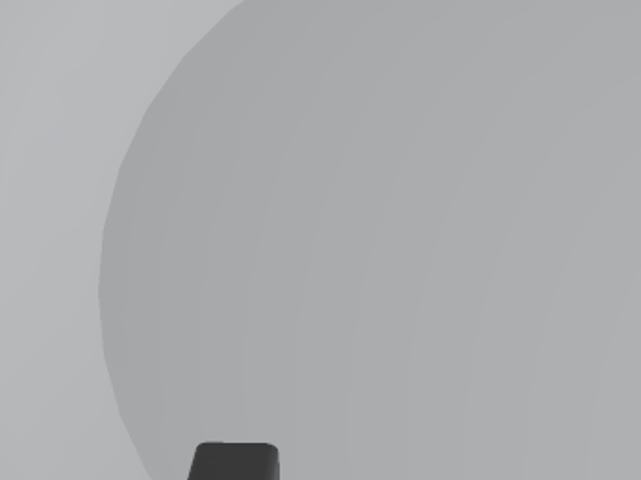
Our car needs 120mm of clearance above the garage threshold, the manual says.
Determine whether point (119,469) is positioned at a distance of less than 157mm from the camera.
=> no
